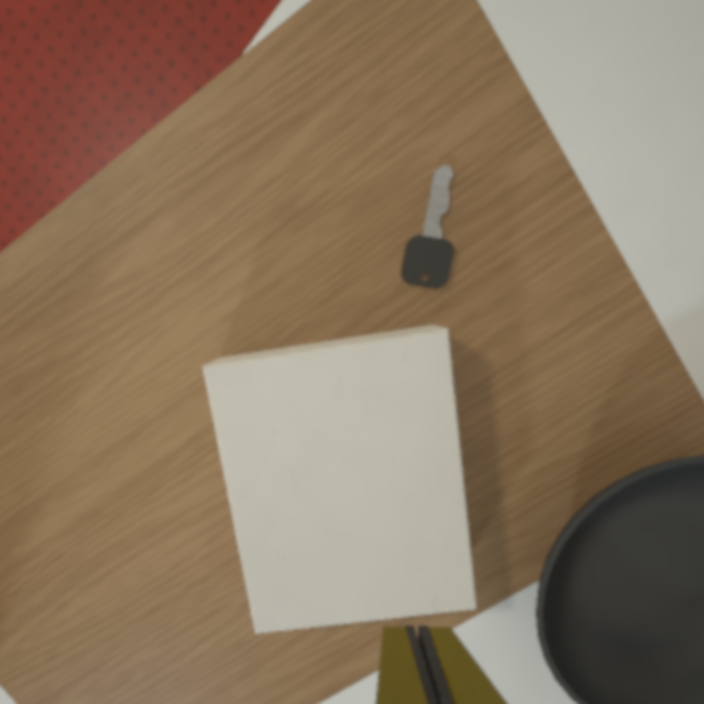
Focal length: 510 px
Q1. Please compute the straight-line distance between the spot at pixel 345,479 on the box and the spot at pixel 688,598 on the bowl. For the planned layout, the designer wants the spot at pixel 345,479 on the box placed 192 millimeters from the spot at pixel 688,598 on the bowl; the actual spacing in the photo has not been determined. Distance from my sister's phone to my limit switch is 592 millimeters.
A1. Around 184 millimeters, point to point.

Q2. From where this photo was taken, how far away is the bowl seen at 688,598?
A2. Close to 252 millimeters.

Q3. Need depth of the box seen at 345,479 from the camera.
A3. Somewhere near 210 millimeters.

